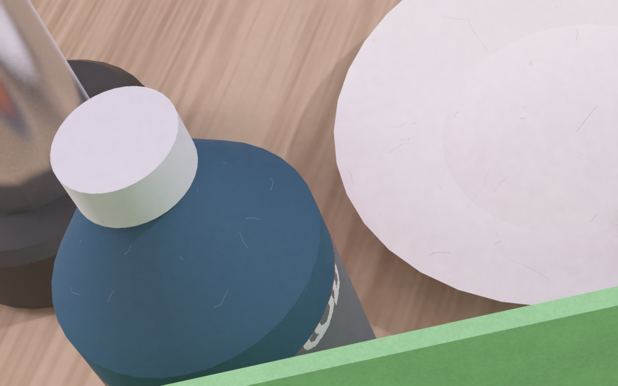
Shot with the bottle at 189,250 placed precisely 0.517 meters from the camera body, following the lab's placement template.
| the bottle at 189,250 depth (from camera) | 0.517 meters |
